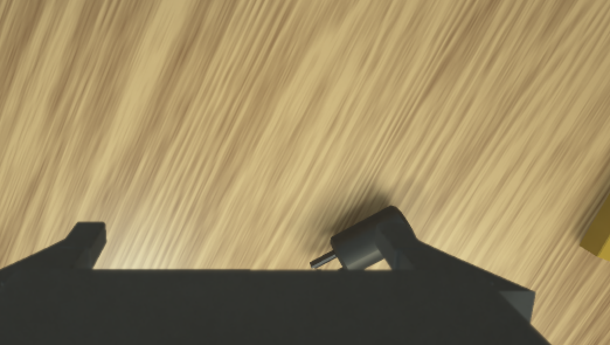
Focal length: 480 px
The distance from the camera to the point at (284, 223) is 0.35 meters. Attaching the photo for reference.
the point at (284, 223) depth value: 0.35 meters.
